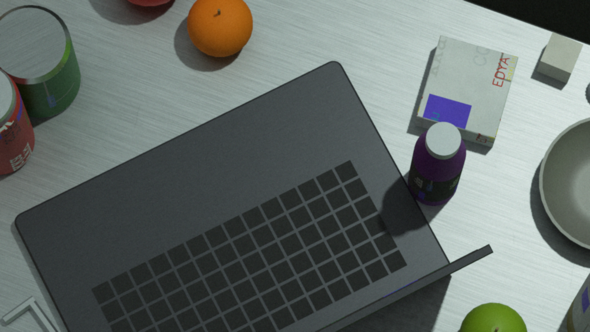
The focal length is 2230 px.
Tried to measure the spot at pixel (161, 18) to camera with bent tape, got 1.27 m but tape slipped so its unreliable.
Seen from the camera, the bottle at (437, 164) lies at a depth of 1.94 m.
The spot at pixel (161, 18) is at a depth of 2.09 m.
